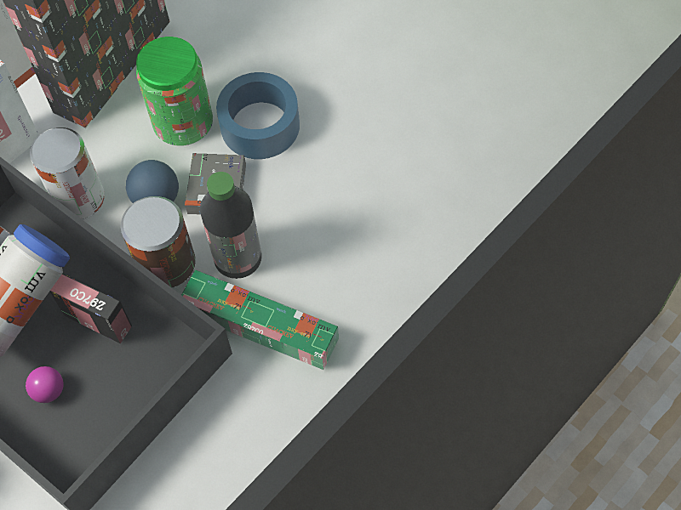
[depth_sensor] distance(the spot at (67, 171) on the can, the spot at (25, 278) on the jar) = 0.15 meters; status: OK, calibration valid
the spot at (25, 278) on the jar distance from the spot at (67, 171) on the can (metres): 0.15
